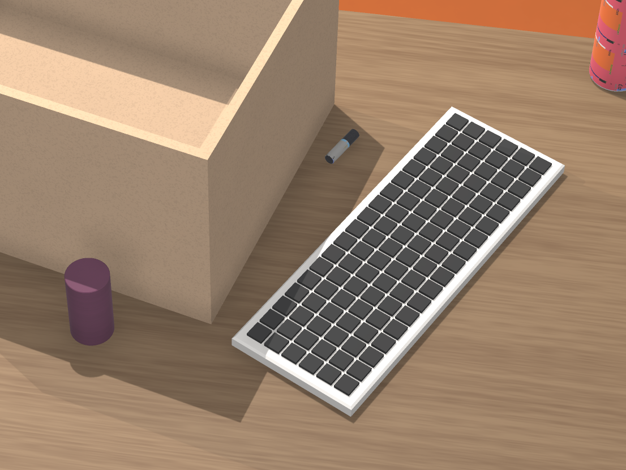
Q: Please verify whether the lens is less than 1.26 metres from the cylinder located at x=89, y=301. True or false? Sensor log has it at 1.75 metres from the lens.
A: false
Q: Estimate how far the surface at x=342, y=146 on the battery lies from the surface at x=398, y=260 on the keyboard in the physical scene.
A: Straight line: 0.15 metres.
